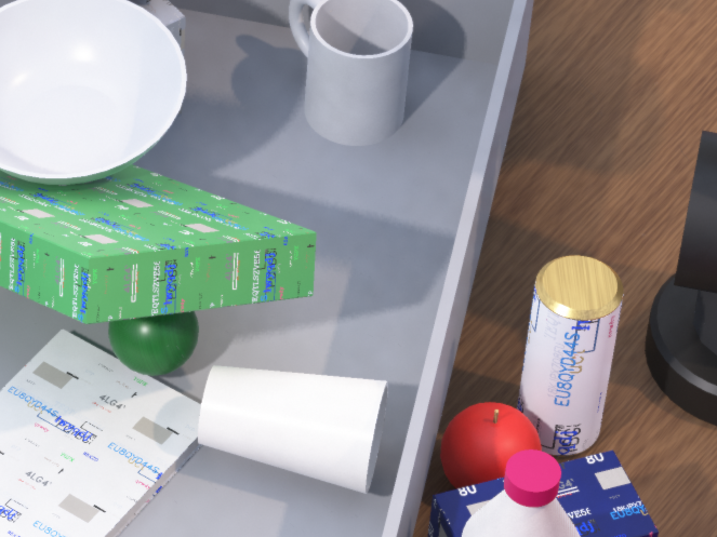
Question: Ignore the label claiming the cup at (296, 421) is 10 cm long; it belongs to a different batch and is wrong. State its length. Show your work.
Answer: Depth: about 212.3 cm
Opposite edges: (203, 402), (380, 438)
Size in the image = sqrt((380 - 203)^2 + (438 - 402)^2) = 181 px
Focal length: about 3510 px
Physical size = depth * size in the image / focal length = 212.3 * 181 / 3510 = 10.9 cm
